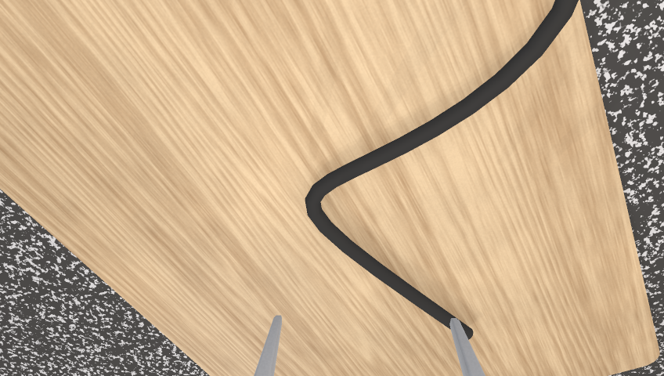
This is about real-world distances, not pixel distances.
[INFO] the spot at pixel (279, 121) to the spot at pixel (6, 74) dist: 10 centimetres
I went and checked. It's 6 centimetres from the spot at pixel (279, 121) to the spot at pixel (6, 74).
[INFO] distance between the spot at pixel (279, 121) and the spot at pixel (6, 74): 6 centimetres
